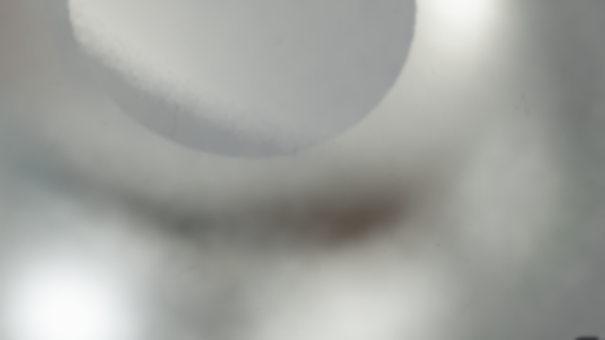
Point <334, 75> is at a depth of 10 inches.
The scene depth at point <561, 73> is 9 inches.
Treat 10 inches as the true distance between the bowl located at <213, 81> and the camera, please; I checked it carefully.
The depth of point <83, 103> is 10 inches.
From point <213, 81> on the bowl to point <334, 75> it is 1 inch.
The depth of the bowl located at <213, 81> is 10 inches.
